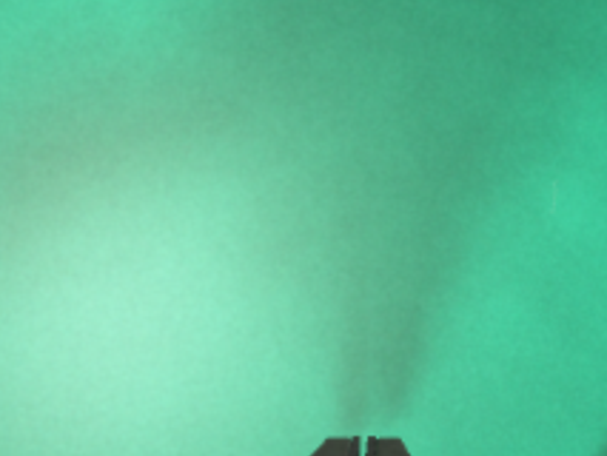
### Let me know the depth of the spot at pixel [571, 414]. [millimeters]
172

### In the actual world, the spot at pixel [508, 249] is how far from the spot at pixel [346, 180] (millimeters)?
34

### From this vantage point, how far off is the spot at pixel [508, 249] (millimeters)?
182

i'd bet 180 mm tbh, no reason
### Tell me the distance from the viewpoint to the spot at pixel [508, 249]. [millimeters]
182

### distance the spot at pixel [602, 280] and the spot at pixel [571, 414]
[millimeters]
28

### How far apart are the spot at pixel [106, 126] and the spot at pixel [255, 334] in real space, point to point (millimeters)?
45

